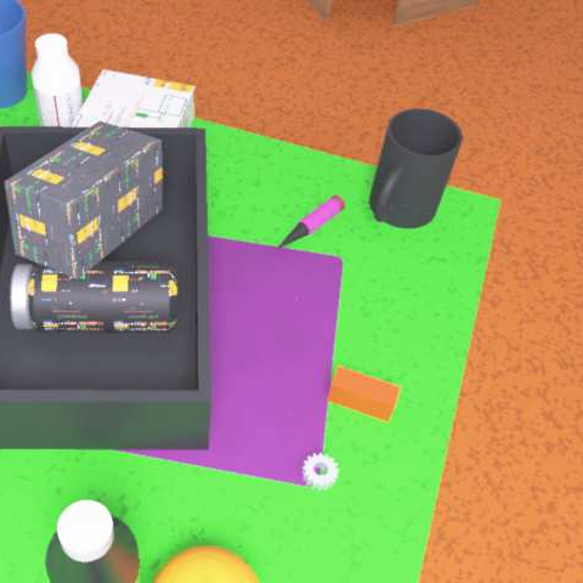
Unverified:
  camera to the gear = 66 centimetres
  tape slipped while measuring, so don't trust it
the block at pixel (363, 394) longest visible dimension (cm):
5.2
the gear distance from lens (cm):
62.3
